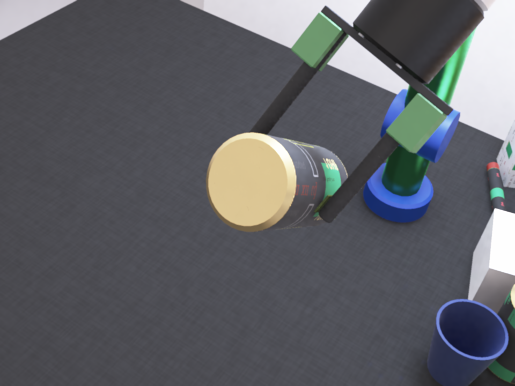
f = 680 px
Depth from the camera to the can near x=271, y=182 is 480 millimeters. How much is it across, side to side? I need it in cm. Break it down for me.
Depth = 48.0 cm (as stated)
Edge pixels: (265, 230), (284, 139)
Apparent size = sqrt((284 - 265)^2 + (230 - 139)^2) = 93 px
Physical size = depth * apparent size / focal length = 48.0 * 93 / 680 = 6.6 cm
